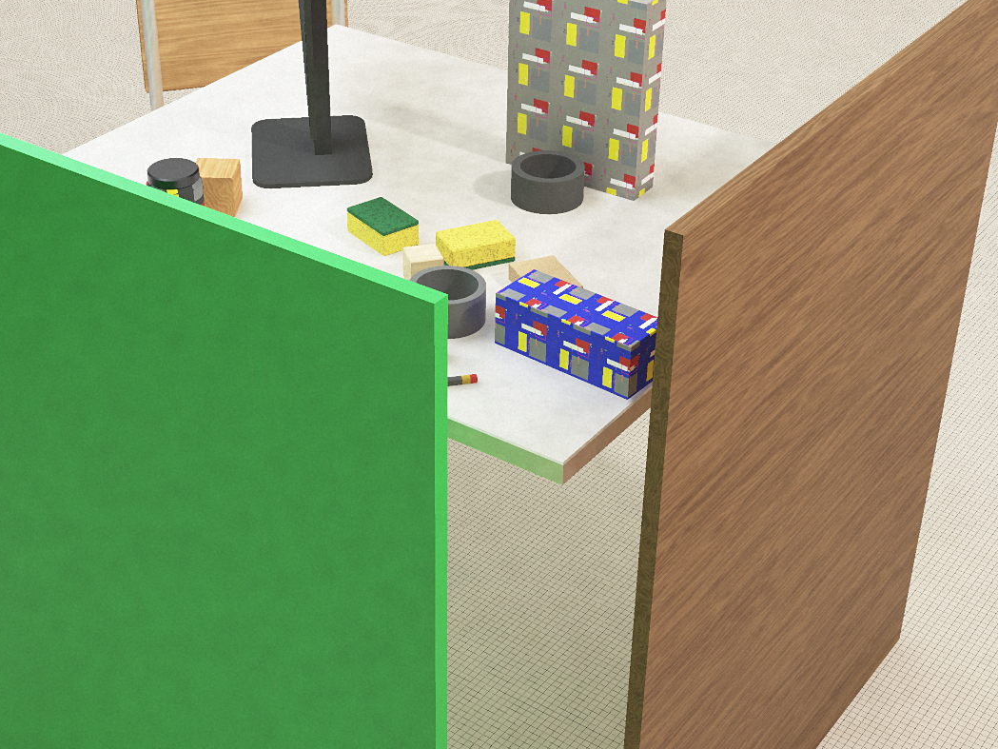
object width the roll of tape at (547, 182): 0.3 ft
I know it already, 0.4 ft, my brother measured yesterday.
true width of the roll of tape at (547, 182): 0.4 ft
